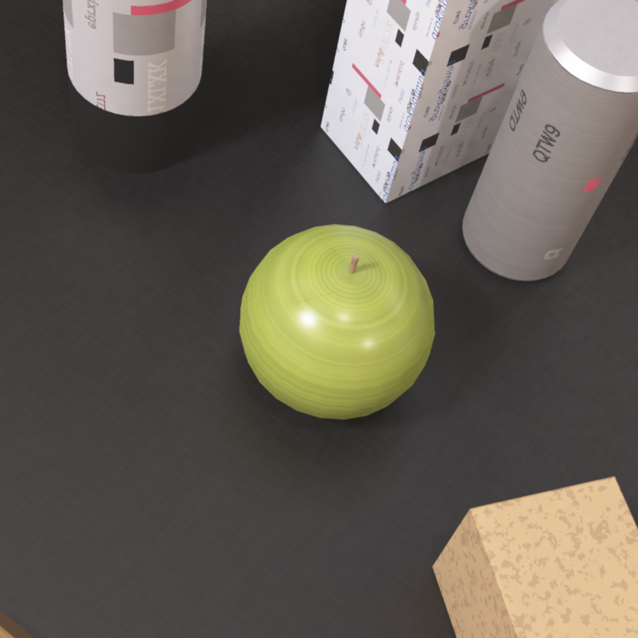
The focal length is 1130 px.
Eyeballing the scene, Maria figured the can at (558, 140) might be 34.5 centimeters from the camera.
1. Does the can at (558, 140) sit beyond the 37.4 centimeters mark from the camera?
yes
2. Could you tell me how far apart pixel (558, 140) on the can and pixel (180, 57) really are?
The vector from pixel (558, 140) on the can to pixel (180, 57) has a length of 16.2 centimeters.
